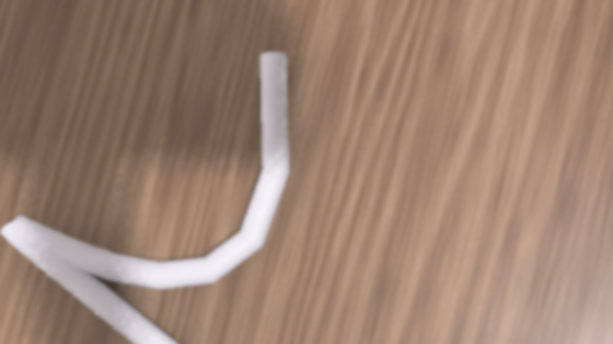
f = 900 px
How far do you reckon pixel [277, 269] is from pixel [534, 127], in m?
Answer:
0.052
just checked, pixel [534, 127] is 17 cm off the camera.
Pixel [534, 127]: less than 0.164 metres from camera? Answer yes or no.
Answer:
no
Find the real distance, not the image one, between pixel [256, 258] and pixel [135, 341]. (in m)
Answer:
0.028
